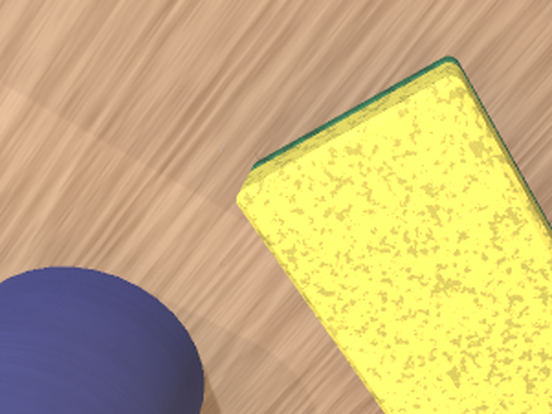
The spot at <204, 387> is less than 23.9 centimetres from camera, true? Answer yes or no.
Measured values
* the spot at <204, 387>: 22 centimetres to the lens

yes

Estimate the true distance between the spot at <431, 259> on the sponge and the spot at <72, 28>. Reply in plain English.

Straight line: 8.9 centimetres.

